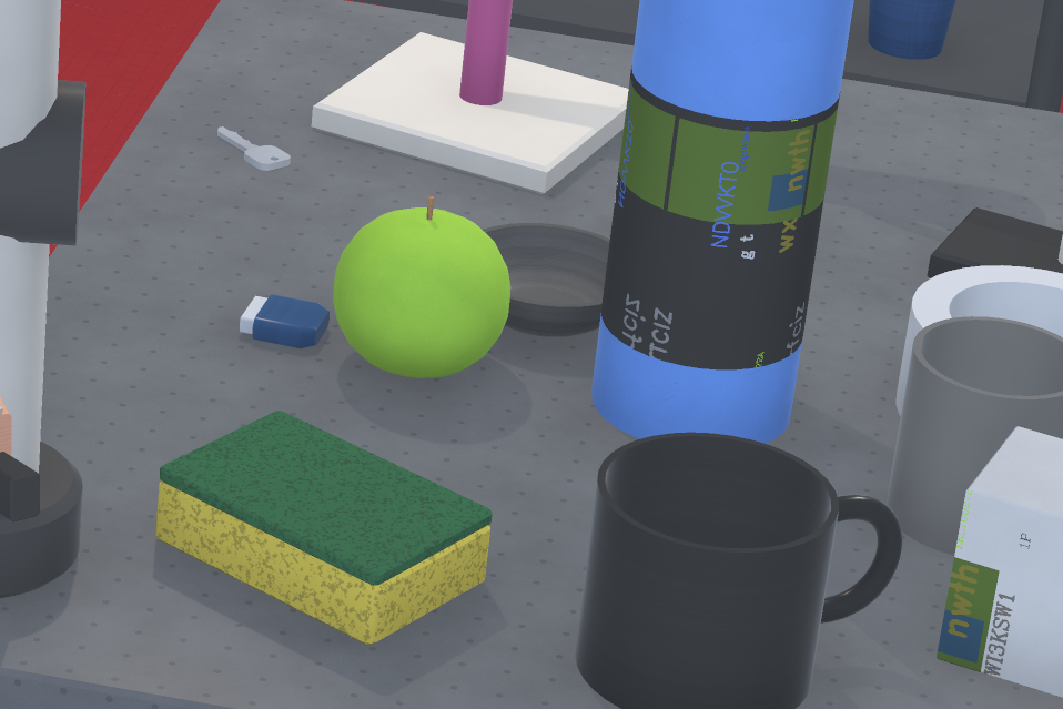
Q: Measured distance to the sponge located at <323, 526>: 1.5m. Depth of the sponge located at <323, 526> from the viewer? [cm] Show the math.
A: Depth = 150.0 cm (given)
Answer: 150.0 cm
